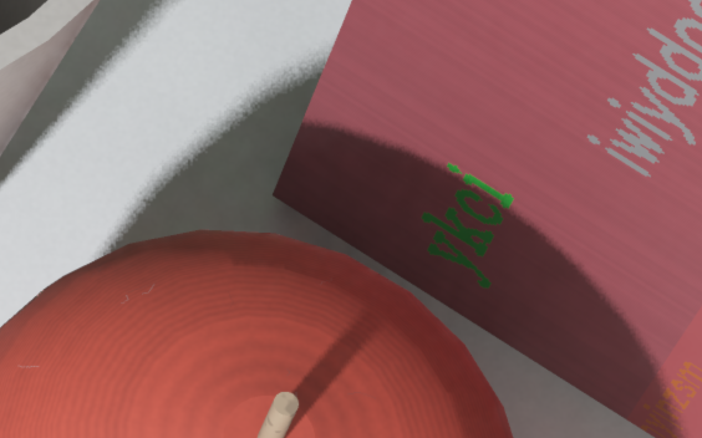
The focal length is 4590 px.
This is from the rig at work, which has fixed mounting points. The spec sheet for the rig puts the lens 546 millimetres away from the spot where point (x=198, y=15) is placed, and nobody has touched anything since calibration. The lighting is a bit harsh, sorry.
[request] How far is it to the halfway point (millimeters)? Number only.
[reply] 273
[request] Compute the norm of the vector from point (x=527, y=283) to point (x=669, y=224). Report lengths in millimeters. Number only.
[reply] 33
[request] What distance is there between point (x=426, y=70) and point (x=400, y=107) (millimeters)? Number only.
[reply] 11
